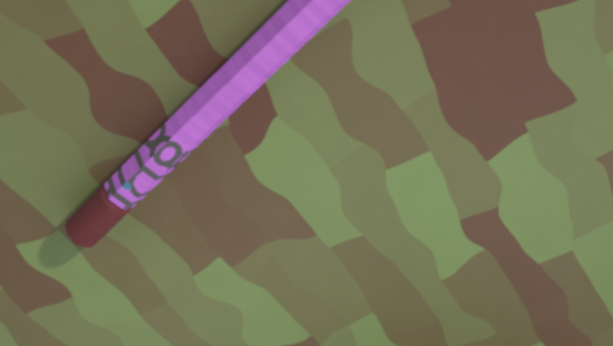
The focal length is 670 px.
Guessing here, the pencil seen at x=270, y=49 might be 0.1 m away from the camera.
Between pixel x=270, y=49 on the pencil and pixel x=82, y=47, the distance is 0.03 m.
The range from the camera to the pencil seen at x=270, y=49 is 0.11 m.
